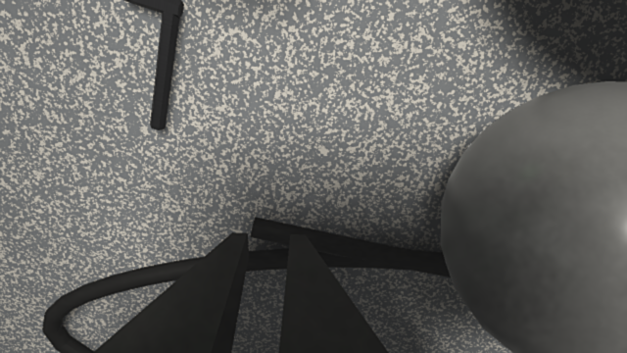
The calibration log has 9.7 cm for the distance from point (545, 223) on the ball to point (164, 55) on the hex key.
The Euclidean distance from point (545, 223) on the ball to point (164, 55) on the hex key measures 9.7 cm.
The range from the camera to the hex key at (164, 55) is 10.6 cm.
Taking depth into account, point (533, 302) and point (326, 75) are 7.3 cm apart.
